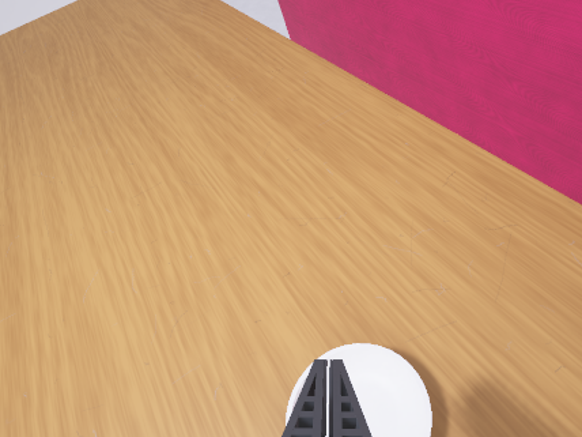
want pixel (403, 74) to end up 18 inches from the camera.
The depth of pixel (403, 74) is 36 inches.
